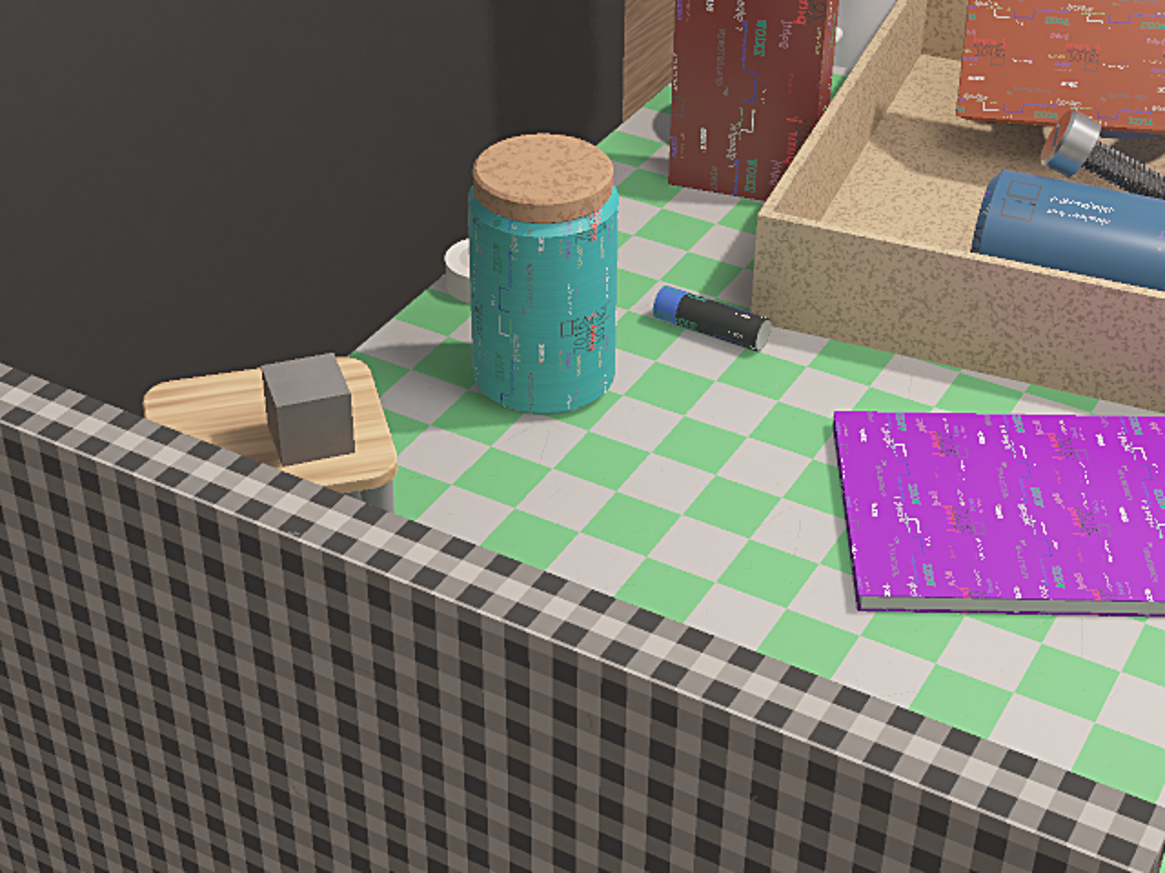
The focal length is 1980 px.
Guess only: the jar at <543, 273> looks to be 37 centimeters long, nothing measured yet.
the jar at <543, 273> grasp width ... 8 centimeters
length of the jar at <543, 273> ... 16 centimeters
